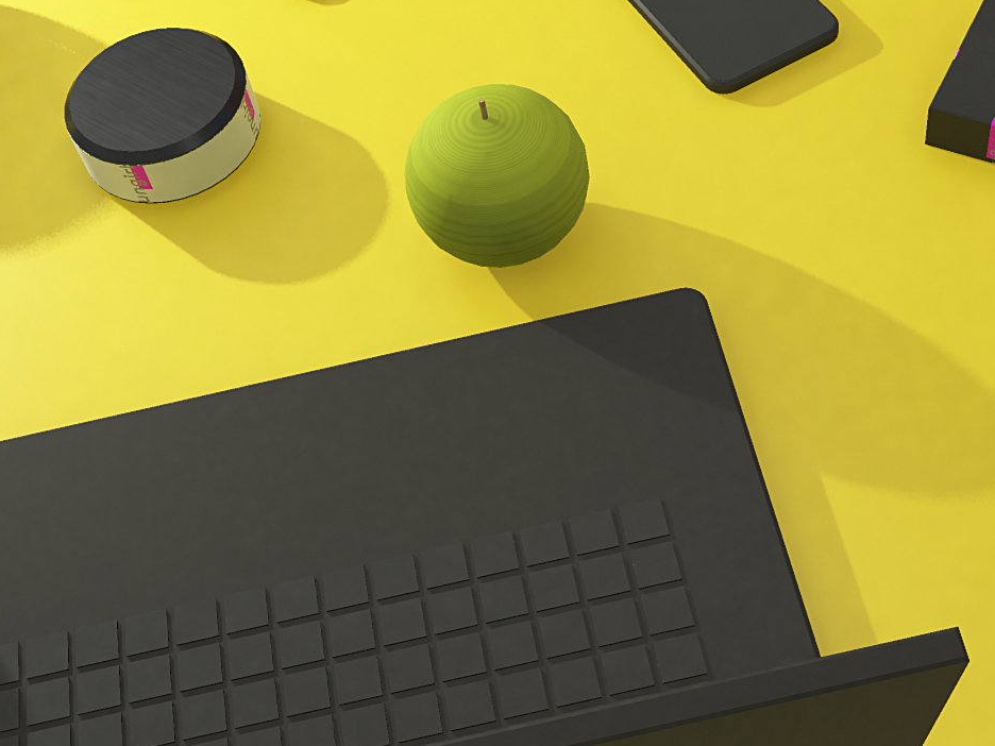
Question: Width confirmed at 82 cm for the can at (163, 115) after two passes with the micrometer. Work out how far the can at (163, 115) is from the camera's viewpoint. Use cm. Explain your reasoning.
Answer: 82 cm can't be right, so I'll go by the picture.
Real size ≈ 8.2 cm
Edge pixels: (81, 156), (246, 73)
Size in the image = √((246 − 81)² + (156 − 73)²) = 185 px
Focal length ≈ 1690 px
Depth = focal length × real size ÷ size in the image = 1690 × 8.2 ÷ 185 = 74.9 cm
